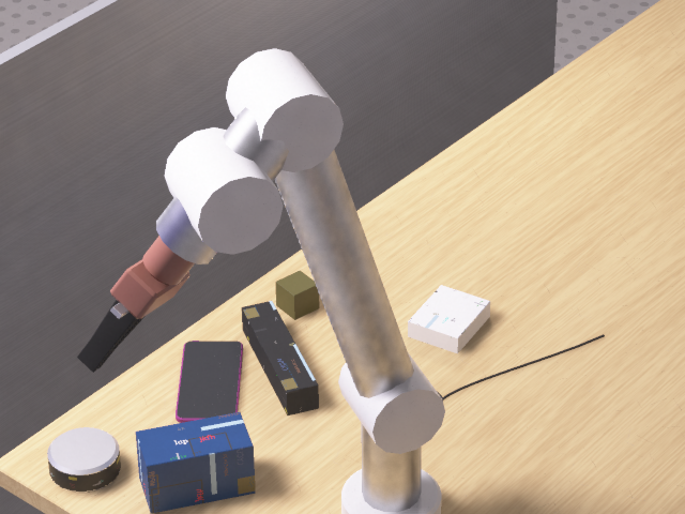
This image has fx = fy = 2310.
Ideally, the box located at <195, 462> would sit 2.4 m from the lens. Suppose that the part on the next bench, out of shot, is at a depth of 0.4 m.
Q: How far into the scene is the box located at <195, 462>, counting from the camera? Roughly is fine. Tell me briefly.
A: Estimated at 2.7 m.
